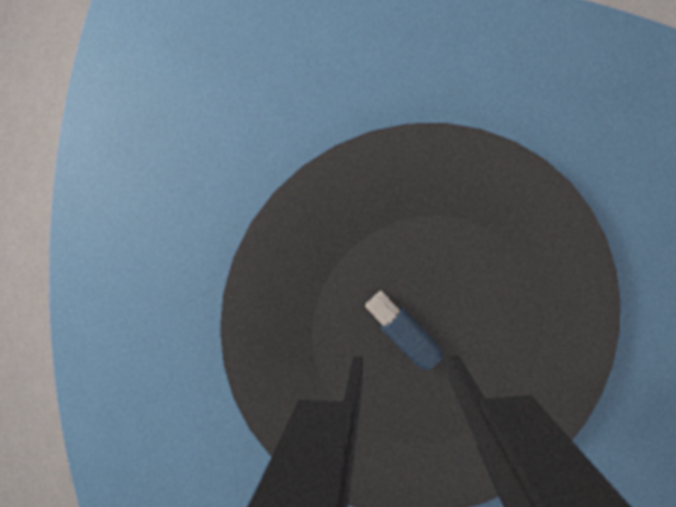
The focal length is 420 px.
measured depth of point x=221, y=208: 9.5 inches
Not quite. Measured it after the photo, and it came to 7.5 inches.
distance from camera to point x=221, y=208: 7.5 inches
